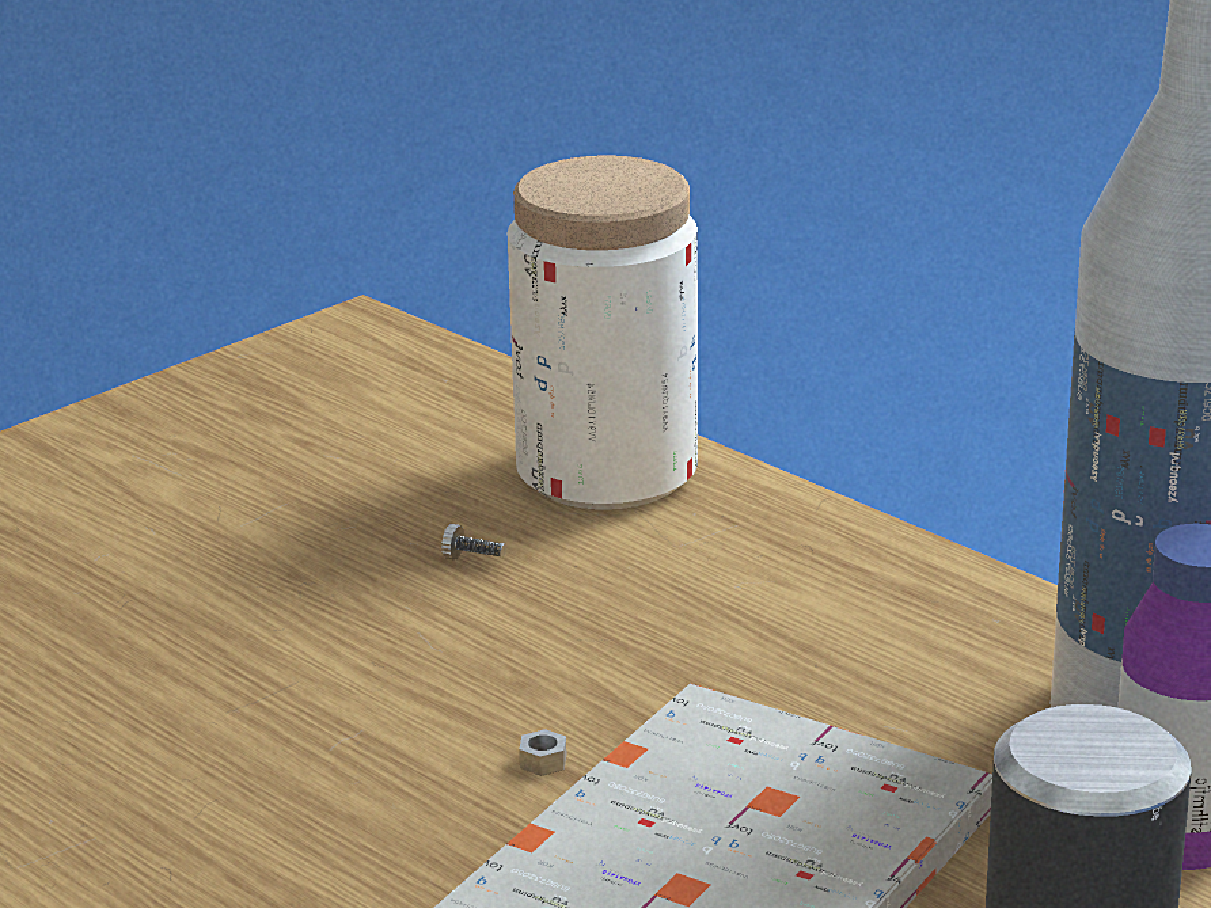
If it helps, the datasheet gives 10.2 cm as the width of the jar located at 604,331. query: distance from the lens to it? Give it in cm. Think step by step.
Actual size = 10.2 cm (from the question)
Endpoints: (511, 332), (697, 332)
Size in the image = 697 - 511 = 186 px
Focal length ≈ 2840 px
Distance = focal length × actual size / size in the image = 2840 × 10.2 / 186 = 155.7 cm
